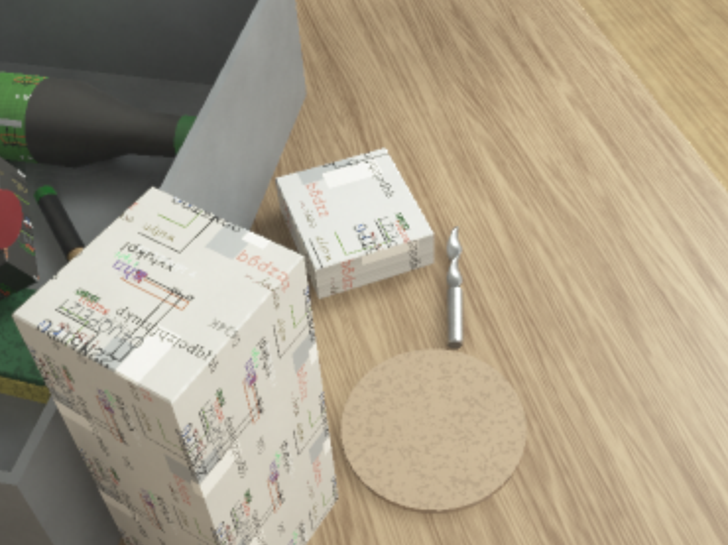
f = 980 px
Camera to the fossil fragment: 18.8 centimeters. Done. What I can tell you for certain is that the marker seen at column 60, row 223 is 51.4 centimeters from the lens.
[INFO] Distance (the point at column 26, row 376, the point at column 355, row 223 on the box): 16.7 centimeters.
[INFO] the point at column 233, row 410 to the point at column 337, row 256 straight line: 18.3 centimeters.
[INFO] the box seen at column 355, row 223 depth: 49 centimeters.
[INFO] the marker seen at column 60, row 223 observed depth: 51.4 centimeters.
